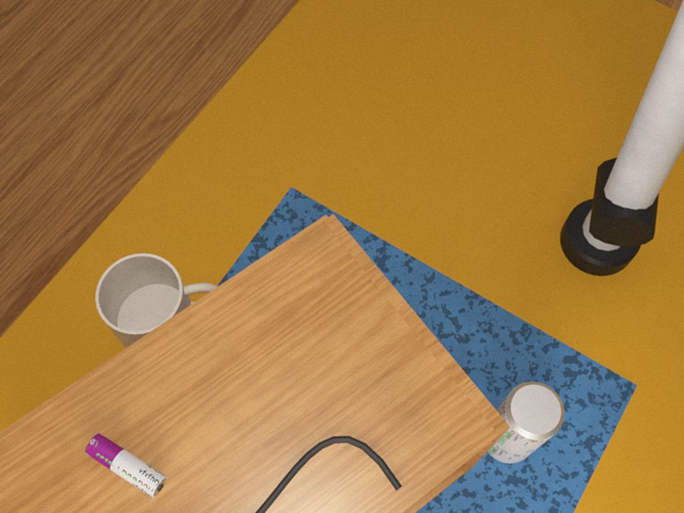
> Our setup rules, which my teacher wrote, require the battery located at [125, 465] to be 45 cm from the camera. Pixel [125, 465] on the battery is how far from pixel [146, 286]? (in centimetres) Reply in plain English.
From pixel [125, 465] on the battery to pixel [146, 286] it is 32.3 cm.
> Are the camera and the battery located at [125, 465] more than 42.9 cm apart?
yes
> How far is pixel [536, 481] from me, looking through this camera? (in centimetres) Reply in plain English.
Pixel [536, 481] has a depth from the camera of 84.4 cm.
